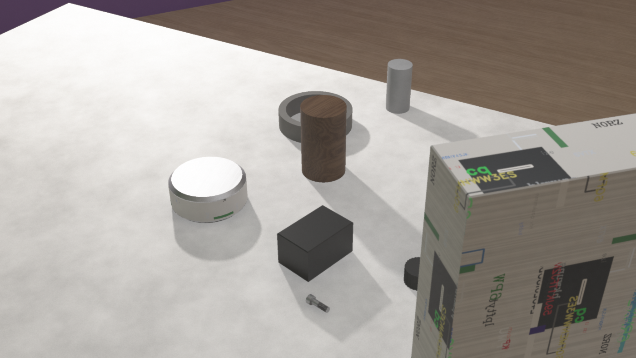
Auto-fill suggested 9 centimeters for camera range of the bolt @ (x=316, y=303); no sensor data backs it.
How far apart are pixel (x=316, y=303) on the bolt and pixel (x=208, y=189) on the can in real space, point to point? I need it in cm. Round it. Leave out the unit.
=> 19
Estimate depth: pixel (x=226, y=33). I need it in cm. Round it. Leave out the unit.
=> 315
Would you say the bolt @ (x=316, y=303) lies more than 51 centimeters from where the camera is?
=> yes
